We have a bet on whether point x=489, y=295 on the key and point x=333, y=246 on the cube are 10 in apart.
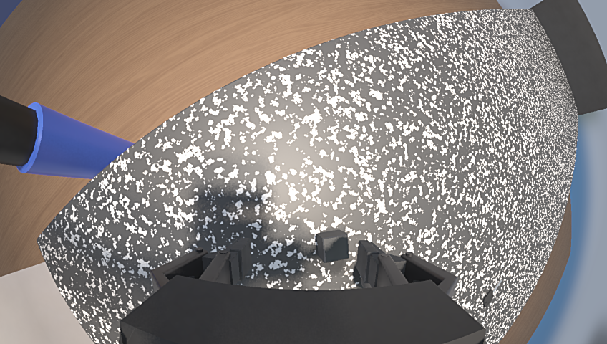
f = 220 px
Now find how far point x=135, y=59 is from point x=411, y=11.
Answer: 77.3 in
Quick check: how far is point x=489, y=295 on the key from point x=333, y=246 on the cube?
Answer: 12.8 in
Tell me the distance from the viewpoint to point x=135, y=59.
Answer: 35.6 in
